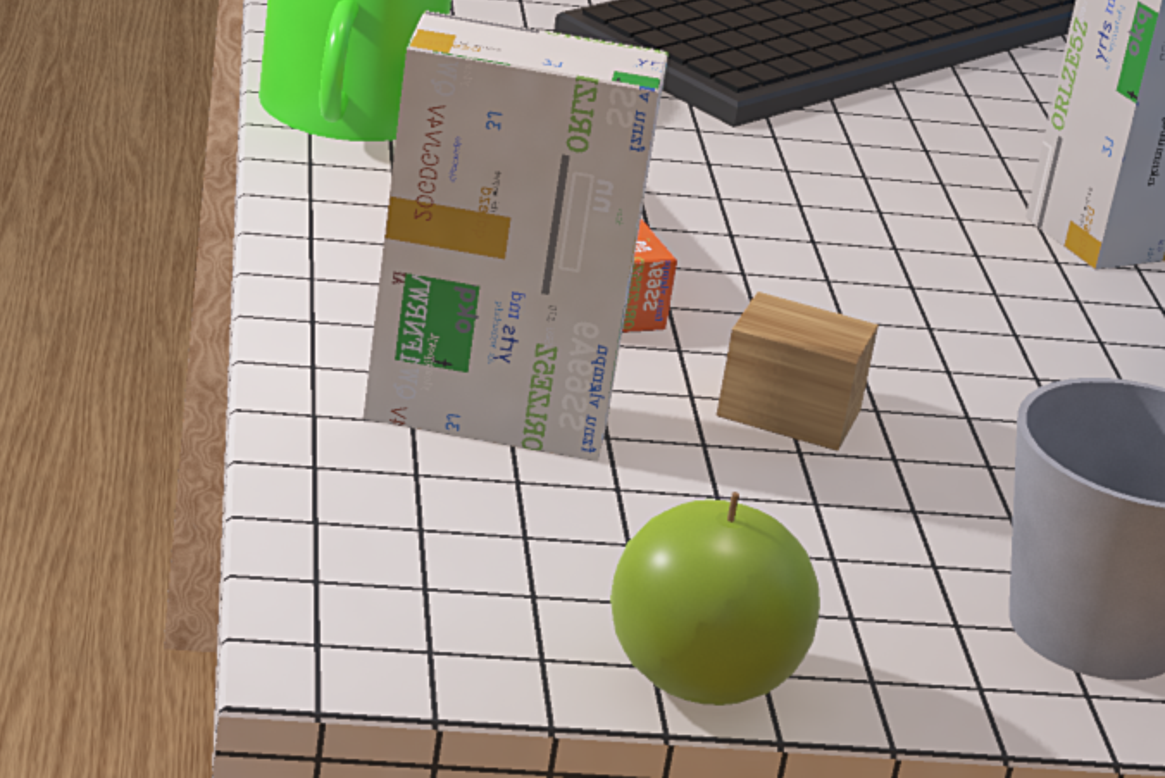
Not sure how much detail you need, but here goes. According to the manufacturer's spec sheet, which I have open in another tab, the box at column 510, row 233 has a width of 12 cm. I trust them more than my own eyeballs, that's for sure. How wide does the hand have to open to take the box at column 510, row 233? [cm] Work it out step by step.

Real span ≈ 12.0 cm (given)
So the width is 12.0 cm.
